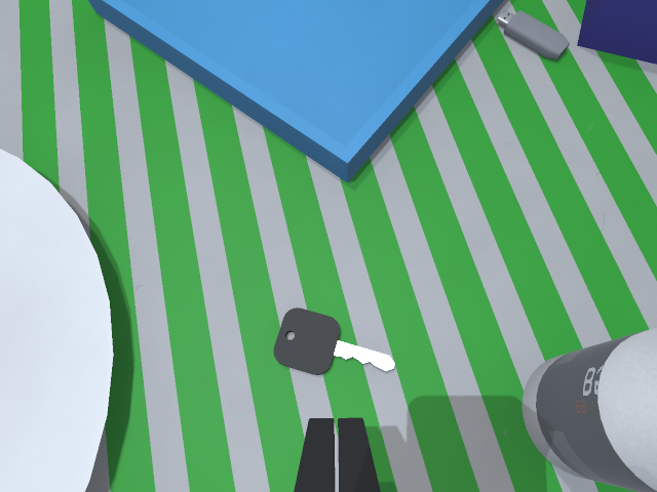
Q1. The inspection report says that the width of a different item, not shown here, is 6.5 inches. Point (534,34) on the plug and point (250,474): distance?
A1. 10.1 inches.

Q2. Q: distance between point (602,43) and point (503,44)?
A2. 2 inches.

